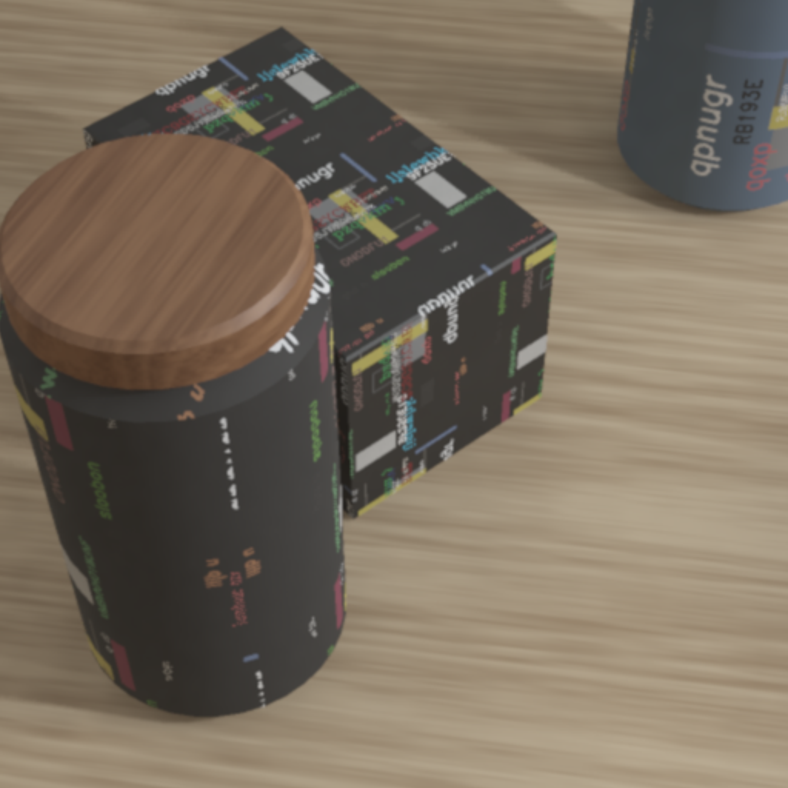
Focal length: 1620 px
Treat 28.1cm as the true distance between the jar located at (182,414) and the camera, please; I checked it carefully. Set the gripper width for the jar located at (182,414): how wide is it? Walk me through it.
Depth: about 28.1 cm, as given
Endpoints: (38, 466), (334, 382)
Apparent size = sqrt((334 - 38)^2 + (466 - 382)^2) = 308 px
Physical size = depth * apparent size / focal length = 28.1 * 308 / 1620 = 5.3 cm
